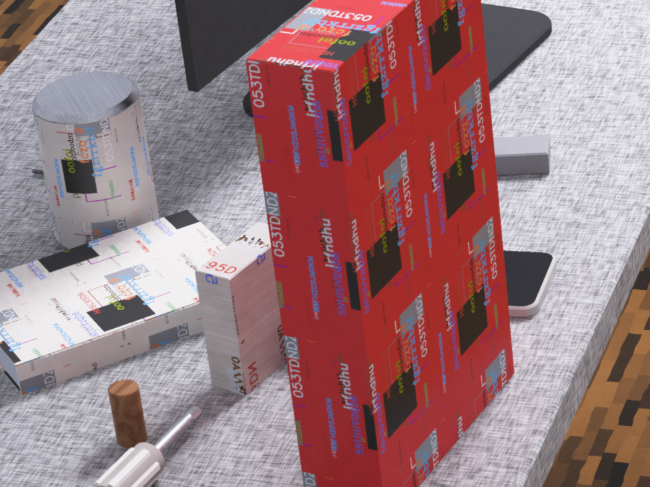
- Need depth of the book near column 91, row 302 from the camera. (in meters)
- 1.82 m
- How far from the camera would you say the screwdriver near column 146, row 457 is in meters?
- 1.65 m
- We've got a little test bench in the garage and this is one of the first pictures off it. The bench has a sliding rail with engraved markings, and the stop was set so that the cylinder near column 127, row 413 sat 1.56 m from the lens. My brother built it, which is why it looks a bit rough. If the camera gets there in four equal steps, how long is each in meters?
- 0.39 m
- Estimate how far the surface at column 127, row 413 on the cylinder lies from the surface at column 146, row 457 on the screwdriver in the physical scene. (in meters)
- 0.04 m
